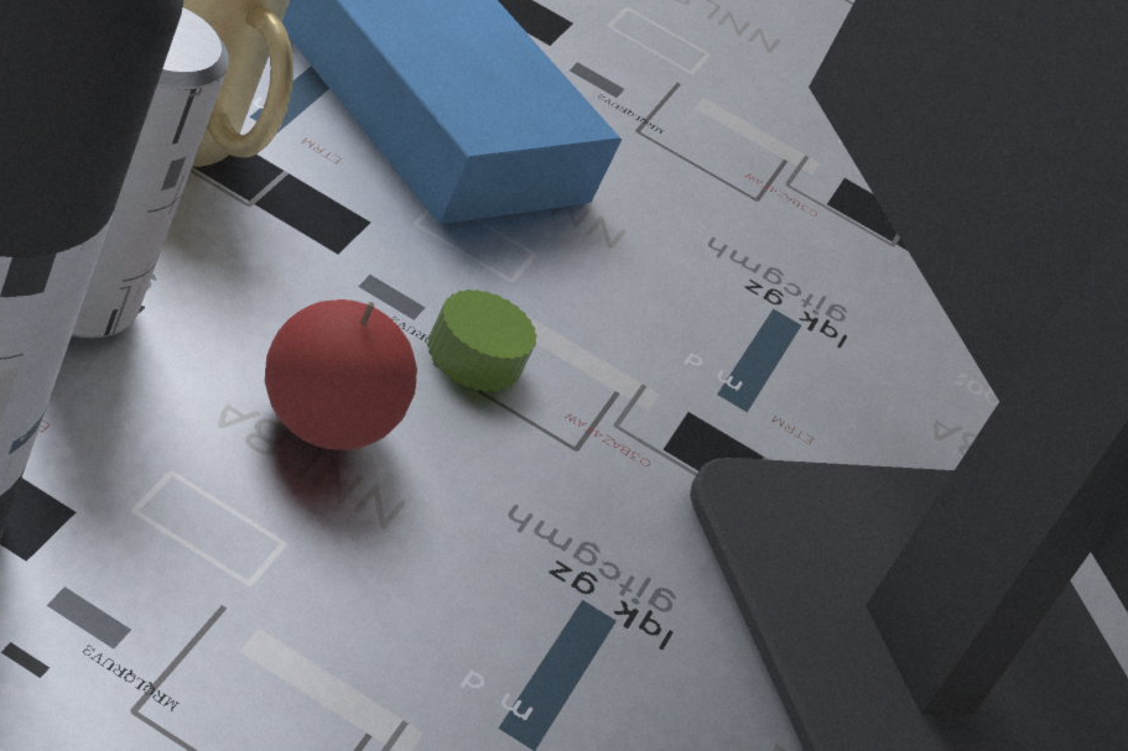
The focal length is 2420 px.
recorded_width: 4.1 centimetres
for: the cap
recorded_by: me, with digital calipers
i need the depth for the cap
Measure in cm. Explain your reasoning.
Physical size: about 4.1 cm (from the question)
Edges: (437, 318), (525, 362)
Apparent size = sqrt((525 - 437)^2 + (362 - 318)^2) = 98 px
Depth = focal length * physical size / apparent size = 2420 * 4.1 / 98 = 101.2 cm
